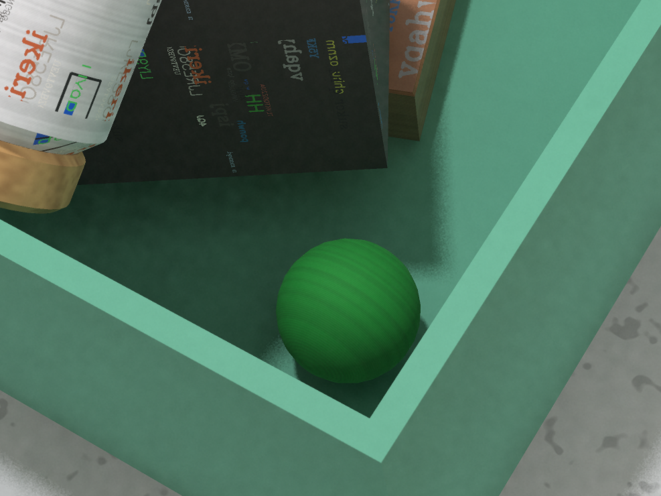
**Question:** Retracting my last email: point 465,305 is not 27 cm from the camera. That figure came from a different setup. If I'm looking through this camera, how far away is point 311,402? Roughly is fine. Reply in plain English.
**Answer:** That's 34 cm.

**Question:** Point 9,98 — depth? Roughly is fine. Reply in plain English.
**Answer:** About 37 cm.

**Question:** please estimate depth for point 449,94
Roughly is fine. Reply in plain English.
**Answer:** Around 51 cm.

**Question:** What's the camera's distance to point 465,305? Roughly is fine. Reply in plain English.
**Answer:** Depth: 35 cm.

